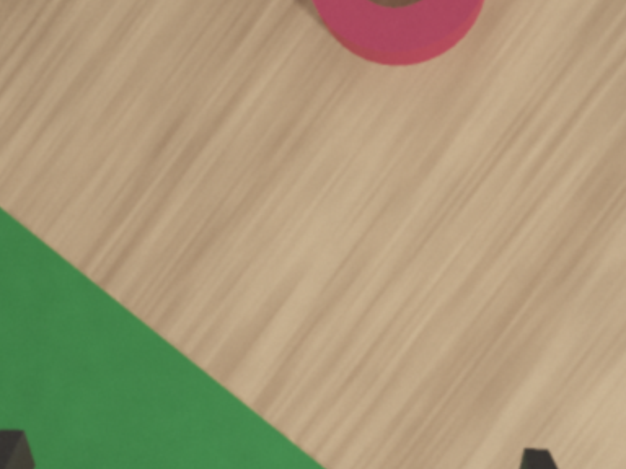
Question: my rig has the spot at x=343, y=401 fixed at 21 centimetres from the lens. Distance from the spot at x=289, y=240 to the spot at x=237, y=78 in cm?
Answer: 4.7 cm

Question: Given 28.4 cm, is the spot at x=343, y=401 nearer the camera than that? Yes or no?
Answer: Yes

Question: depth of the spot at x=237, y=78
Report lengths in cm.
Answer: 21.8 cm

